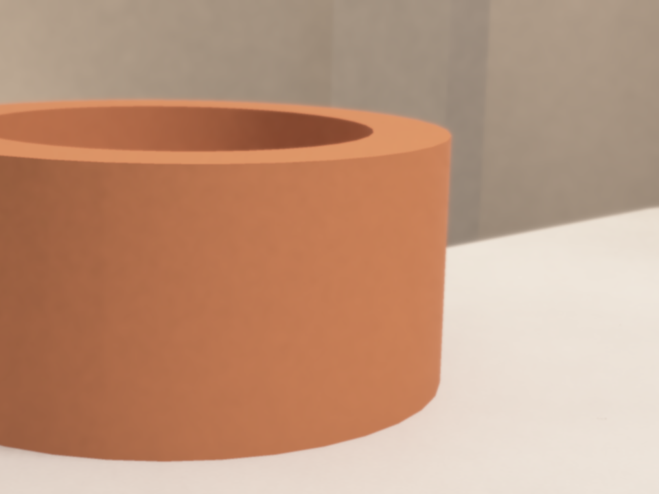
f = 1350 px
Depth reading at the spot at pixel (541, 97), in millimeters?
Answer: 3753 mm
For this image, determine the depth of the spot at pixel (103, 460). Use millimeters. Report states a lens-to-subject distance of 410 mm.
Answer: 410 mm
